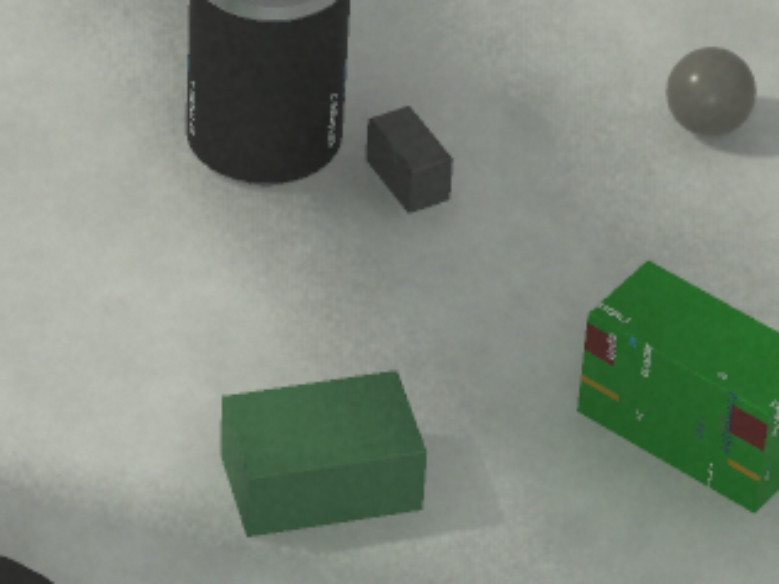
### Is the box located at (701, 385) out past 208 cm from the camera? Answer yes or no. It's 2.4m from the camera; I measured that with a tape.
yes

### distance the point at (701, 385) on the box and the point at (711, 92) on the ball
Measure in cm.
27

